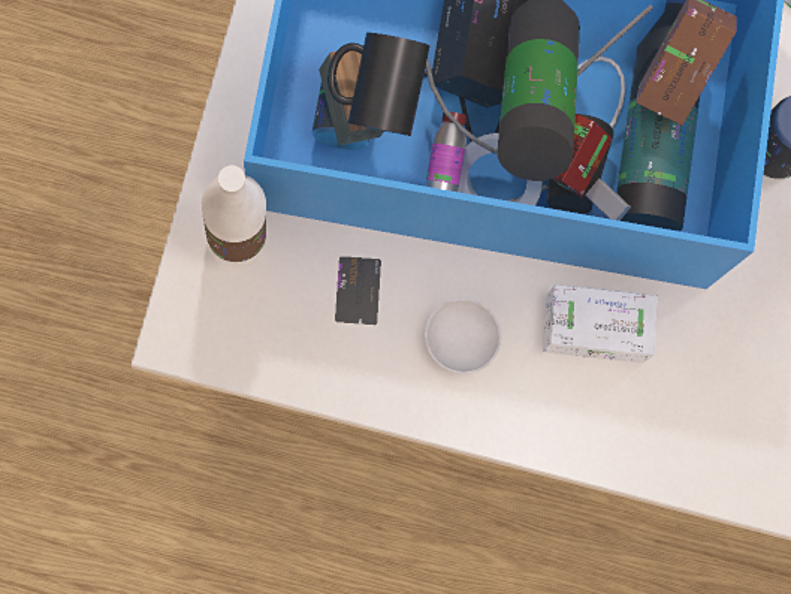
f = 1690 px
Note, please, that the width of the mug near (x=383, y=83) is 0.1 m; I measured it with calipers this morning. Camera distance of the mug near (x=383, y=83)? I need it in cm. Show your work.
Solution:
True span = 10.0 cm (given)
Endpoints: (328, 71), (418, 89)
Apparent span = √((418 − 328)² + (89 − 71)²) = 92 px
Distance = focal length × true span / apparent span = 1690 × 10.0 / 92 = 183.7 cm
